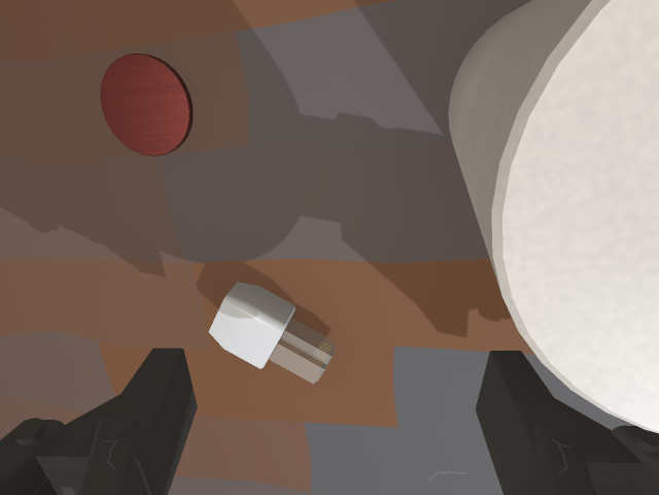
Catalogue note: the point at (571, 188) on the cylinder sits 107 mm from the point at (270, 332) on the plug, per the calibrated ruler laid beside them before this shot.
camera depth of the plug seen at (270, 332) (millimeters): 131
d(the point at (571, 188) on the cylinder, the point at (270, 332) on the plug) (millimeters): 107
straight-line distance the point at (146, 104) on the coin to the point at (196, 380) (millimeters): 98
